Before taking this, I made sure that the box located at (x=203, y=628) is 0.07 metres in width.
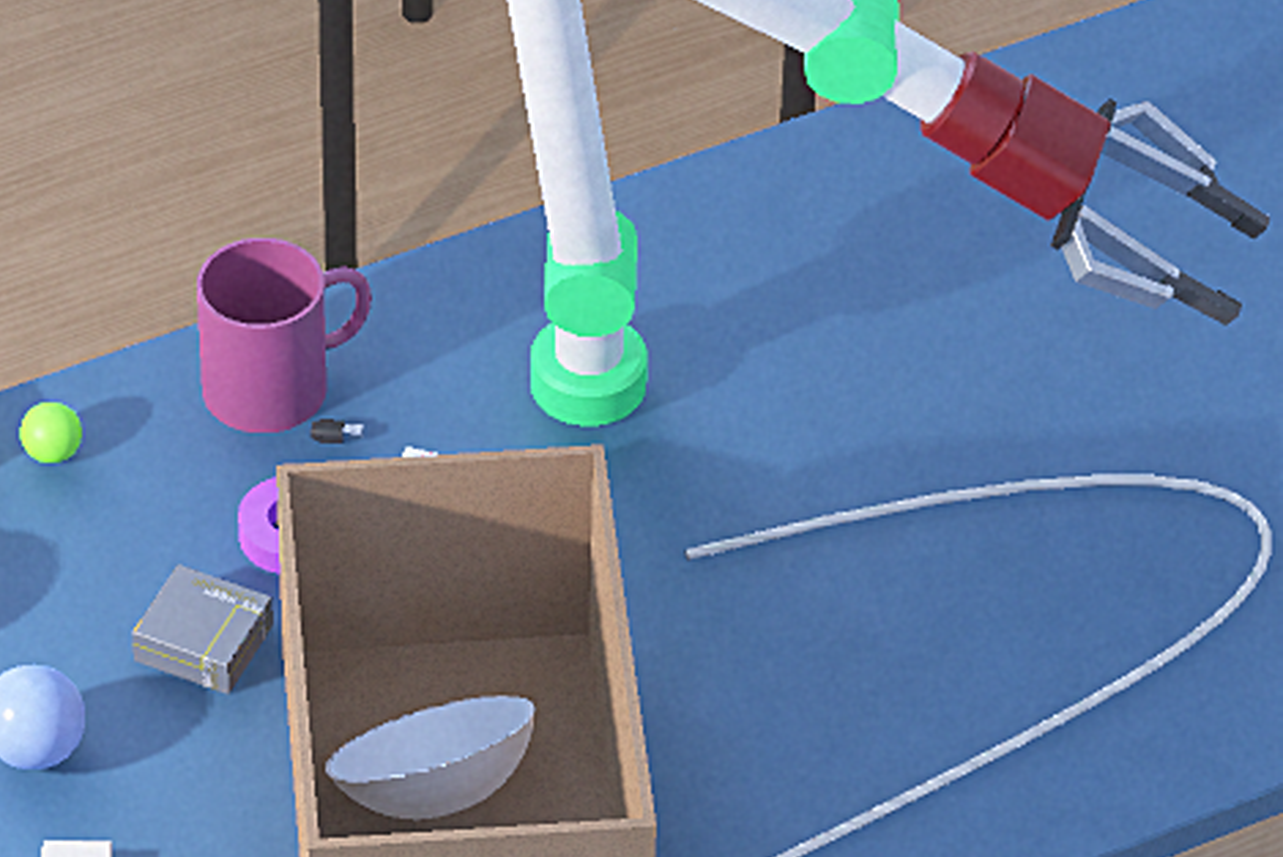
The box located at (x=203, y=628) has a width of 0.07 metres.
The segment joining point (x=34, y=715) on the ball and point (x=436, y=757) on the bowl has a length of 0.24 metres.
